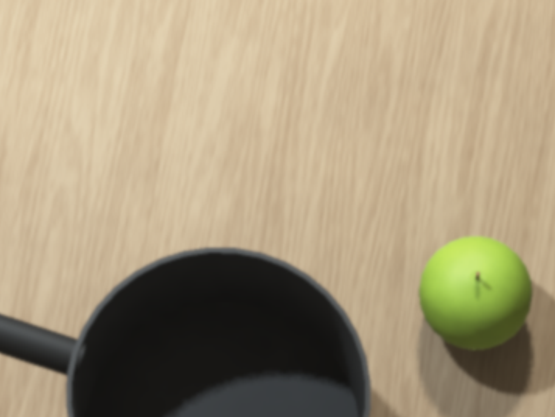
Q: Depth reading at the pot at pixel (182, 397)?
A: 2.74 m
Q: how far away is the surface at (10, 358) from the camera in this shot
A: 2.75 m
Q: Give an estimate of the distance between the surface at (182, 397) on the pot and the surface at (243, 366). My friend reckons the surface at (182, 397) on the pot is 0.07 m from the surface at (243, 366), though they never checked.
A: 0.04 m
